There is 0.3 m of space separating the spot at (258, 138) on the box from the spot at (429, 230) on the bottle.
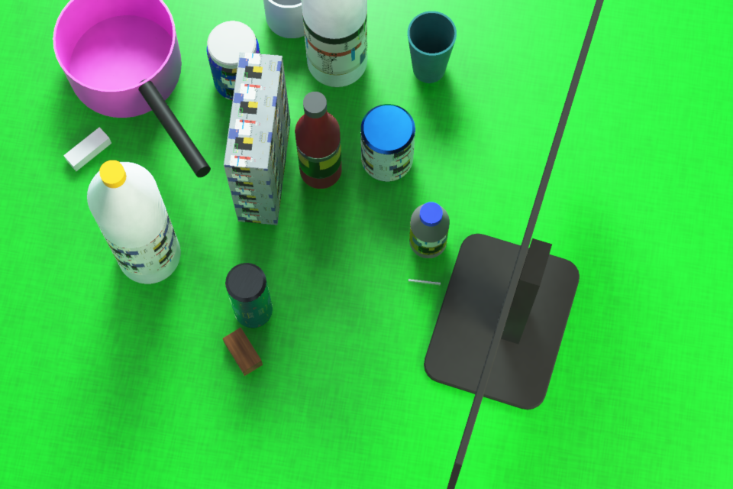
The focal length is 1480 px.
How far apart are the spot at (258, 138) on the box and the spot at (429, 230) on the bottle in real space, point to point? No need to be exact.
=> 0.3 m
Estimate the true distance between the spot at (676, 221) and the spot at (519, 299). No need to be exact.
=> 0.4 m
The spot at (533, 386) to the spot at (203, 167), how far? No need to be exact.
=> 0.6 m
